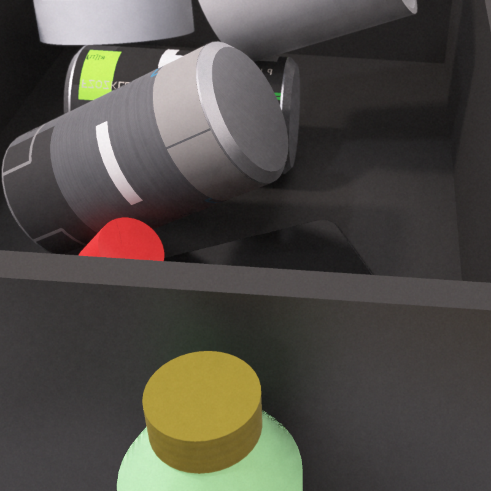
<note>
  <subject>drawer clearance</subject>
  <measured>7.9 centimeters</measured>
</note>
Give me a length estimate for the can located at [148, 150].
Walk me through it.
Depth ≈ 37.6 cm
Edges: (16, 220), (276, 95)
Apparent span = √((276 - 16)² + (220 - 95)²) = 288 px
Focal length ≈ 810 px
True span = depth × apparent span / focal length = 37.6 × 288 / 810 = 13.4 cm
